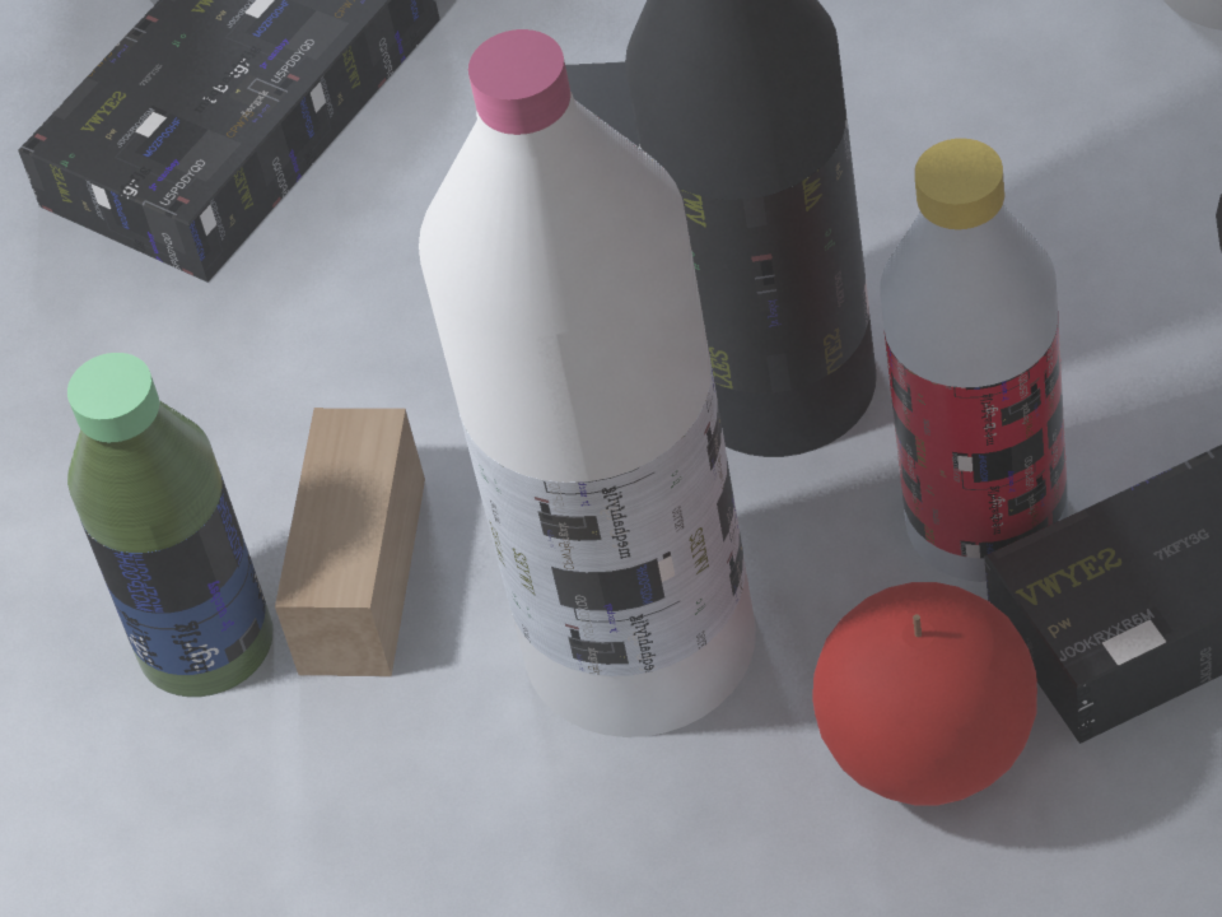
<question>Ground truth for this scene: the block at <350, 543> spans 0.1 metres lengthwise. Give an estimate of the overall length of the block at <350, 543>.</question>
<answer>It's 0.1 metres long.</answer>
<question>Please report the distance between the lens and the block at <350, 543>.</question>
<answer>The depth is 1.31 metres.</answer>
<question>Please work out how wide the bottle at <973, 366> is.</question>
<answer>0.06 metres wide.</answer>
